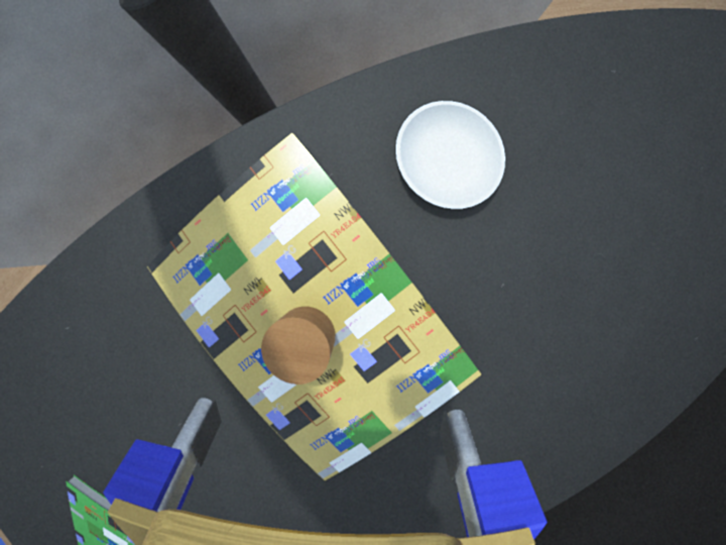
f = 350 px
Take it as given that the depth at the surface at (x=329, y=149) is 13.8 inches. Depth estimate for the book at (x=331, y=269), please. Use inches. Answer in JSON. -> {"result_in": 12.8}
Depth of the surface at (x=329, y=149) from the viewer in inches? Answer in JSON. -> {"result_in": 13.8}
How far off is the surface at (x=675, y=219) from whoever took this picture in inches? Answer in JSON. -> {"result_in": 13.9}
